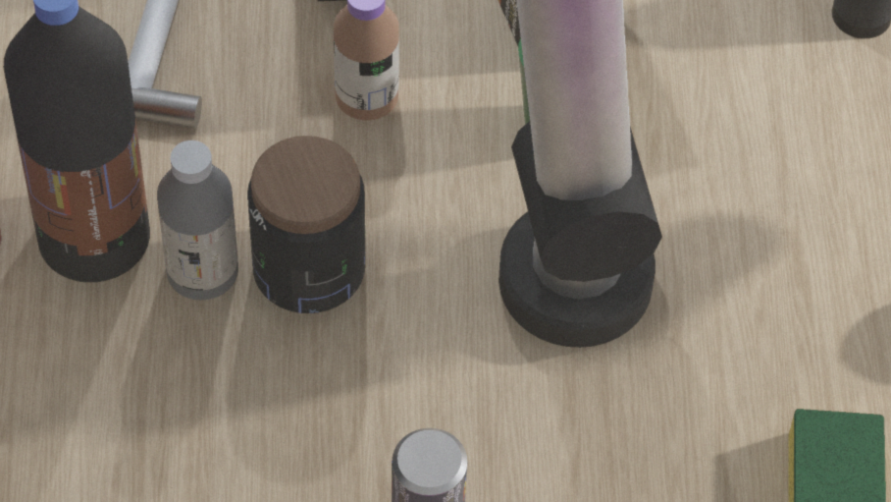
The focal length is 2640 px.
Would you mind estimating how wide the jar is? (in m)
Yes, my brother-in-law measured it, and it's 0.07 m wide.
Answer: The width of the jar is 0.07 m.
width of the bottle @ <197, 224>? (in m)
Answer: For the bottle @ <197, 224>, the width is 0.04 m.
